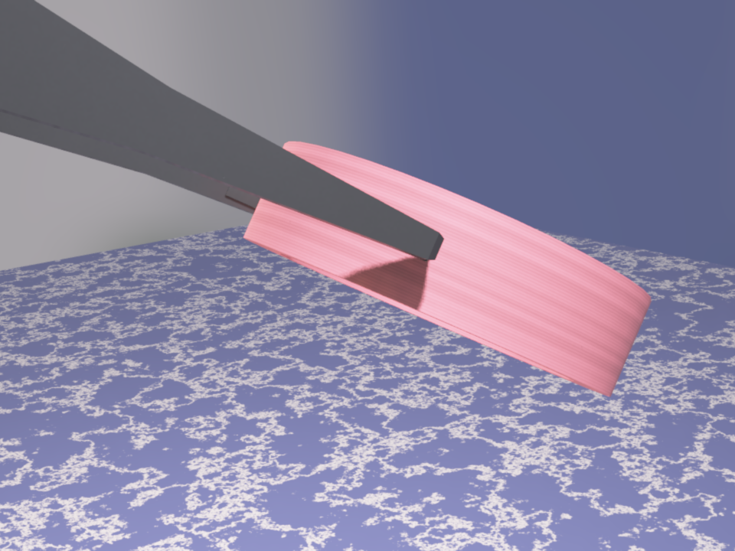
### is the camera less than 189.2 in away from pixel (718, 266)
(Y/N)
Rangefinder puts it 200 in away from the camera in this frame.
N

